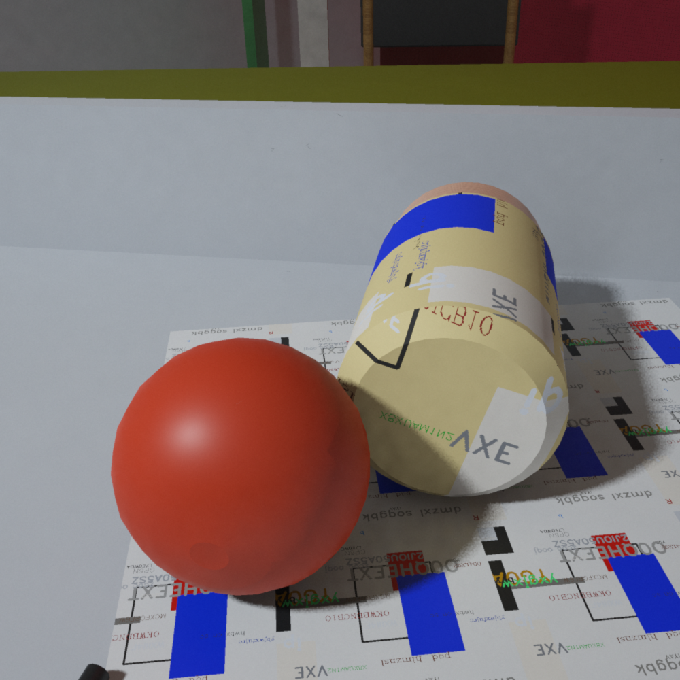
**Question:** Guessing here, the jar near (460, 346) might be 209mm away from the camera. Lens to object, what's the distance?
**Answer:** The jar near (460, 346) sits 200mm from the camera.

